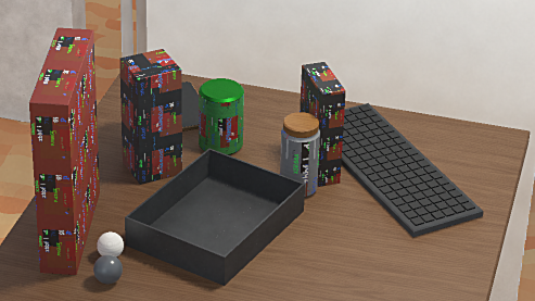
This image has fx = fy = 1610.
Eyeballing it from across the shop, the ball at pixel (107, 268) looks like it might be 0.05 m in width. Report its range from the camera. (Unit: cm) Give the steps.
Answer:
Actual size ~ 4.1 cm
Endpoints: (93, 268), (122, 268)
Apparent size = 122 - 93 = 29 px
Depth = focal length * actual size / apparent size = 1610 * 4.1 / 29 = 227.6 cm
